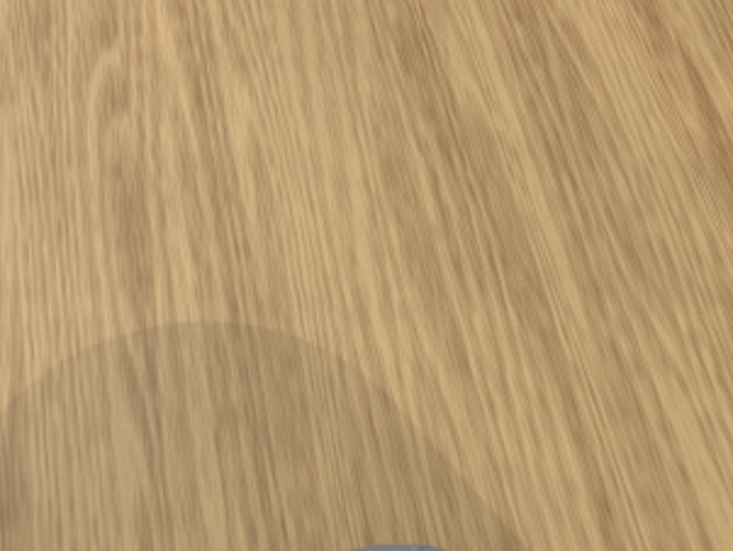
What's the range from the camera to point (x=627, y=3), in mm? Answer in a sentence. It's roughly 389 millimetres from the lens.
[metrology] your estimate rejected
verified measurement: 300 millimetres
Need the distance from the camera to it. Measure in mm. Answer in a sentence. That's 300 millimetres.
